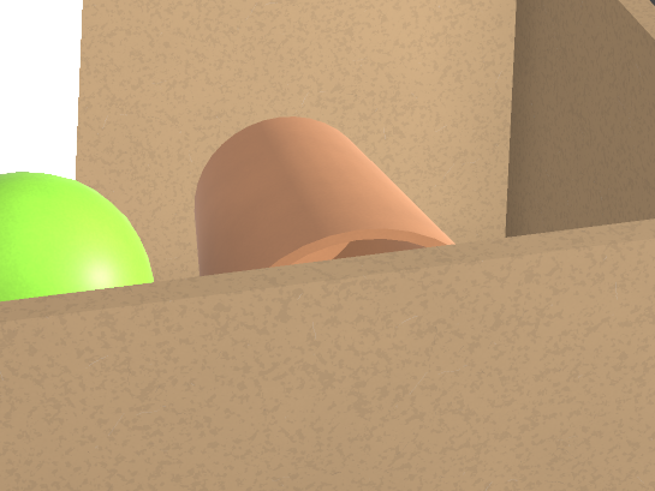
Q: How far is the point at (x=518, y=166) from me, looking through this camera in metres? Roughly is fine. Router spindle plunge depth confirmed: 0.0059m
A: 0.7m.
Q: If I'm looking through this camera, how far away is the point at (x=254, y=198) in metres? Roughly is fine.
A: 0.5m.
